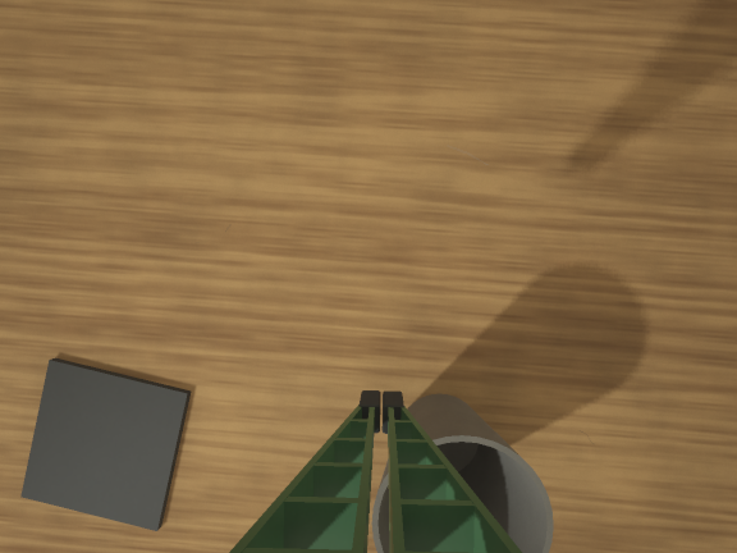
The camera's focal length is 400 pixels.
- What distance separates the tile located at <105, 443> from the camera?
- About 29.8 cm
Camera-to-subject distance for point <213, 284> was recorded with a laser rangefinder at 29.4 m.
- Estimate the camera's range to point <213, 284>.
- 29.4 m can't be right. It looks like about 29.4 cm.
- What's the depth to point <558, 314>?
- About 27.8 cm
